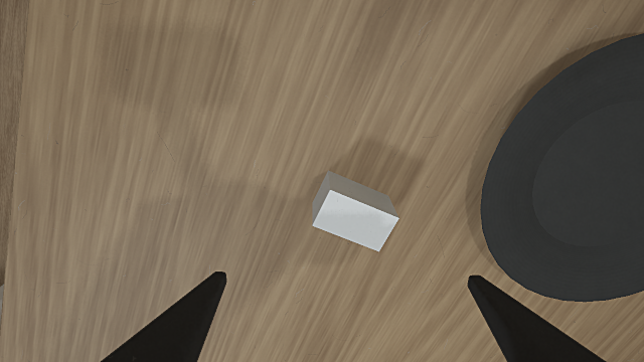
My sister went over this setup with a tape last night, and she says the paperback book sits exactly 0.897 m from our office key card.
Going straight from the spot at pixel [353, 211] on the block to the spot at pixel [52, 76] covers 0.184 m.
